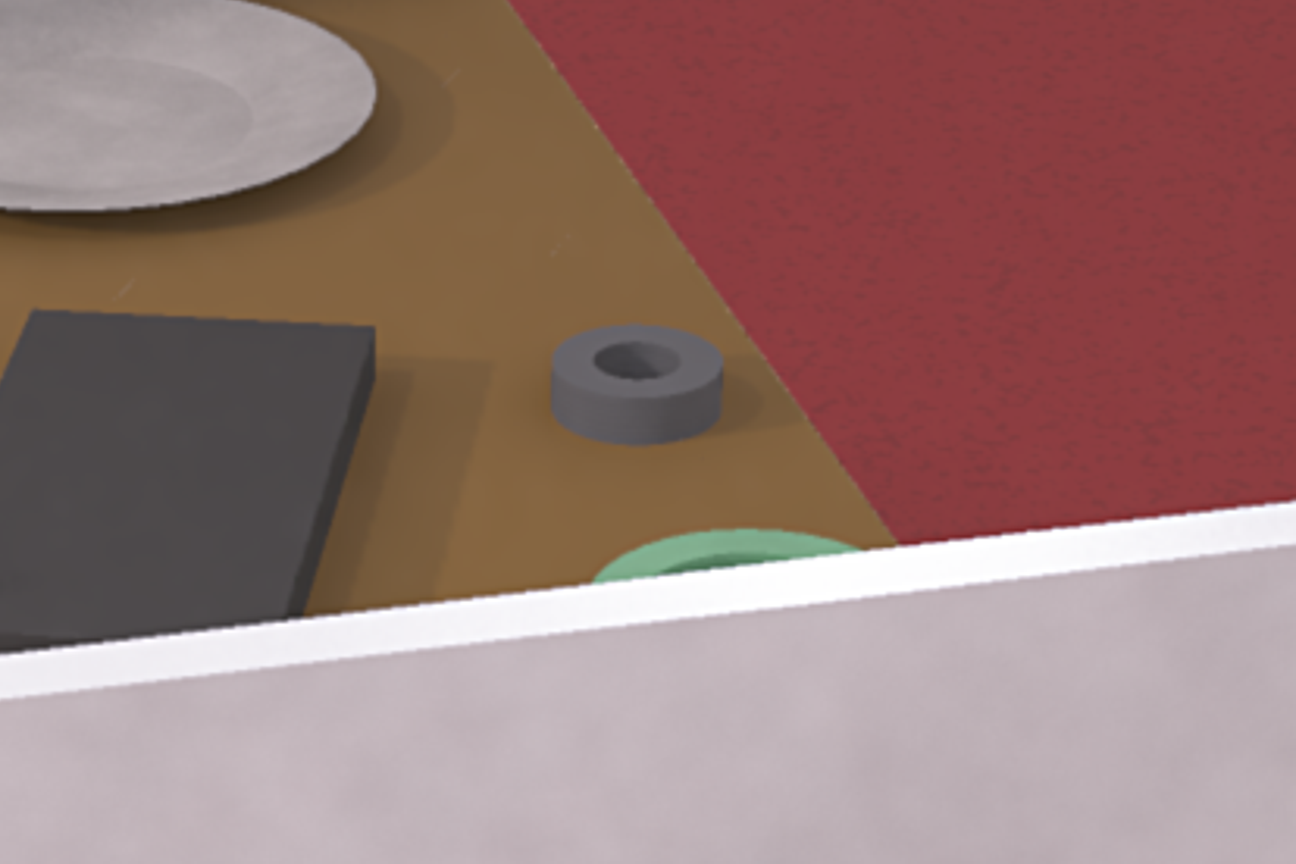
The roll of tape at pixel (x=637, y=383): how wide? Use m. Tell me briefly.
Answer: It measures about 0.06 m.
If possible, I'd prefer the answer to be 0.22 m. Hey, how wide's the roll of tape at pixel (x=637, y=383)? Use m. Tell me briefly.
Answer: Looks like 0.06 m.
